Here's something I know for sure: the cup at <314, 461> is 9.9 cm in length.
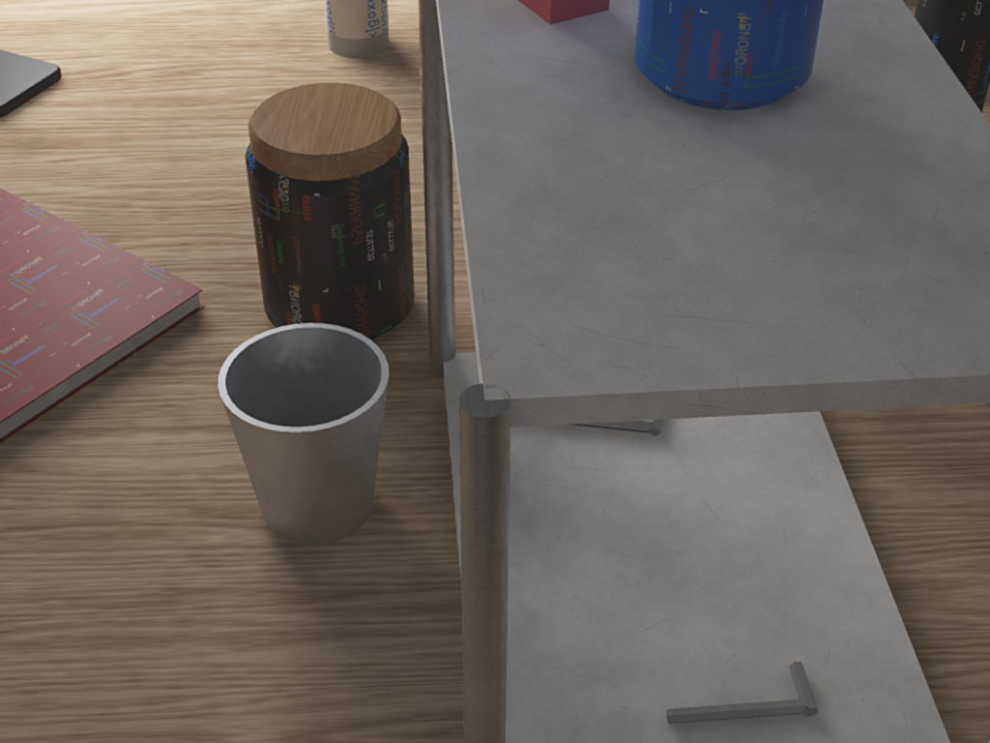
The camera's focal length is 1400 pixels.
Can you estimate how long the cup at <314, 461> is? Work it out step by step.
True span = 9.9 cm (your figure)
So the length is 9.9 cm.
